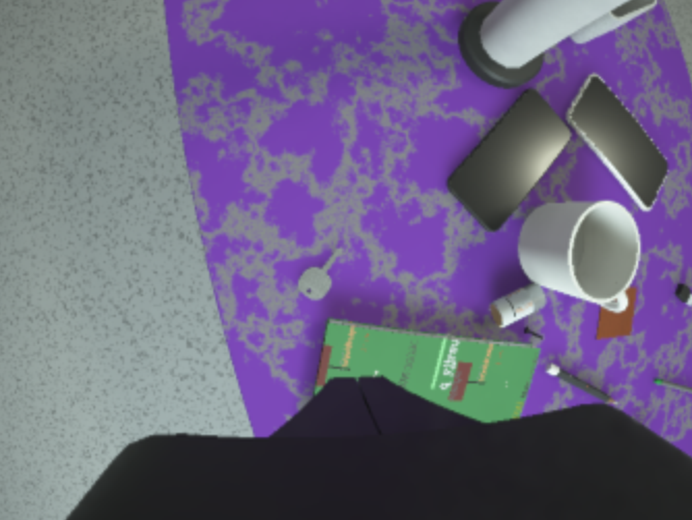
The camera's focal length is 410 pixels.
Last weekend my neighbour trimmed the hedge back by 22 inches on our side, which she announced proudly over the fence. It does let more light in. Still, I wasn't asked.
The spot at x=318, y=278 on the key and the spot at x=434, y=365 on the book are 5.2 inches apart.
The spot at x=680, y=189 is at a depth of 15.5 inches.
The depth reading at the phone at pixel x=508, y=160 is 14.1 inches.
